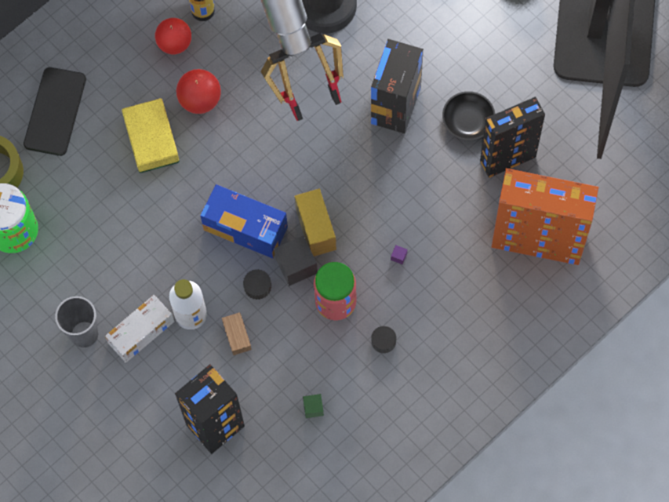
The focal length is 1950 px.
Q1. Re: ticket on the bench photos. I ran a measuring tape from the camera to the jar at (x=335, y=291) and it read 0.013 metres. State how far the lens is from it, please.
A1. It looks closer to 3.2 metres, so I'd double-check that 0.013 metres.

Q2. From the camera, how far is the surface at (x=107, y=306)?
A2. approx. 3.33 metres

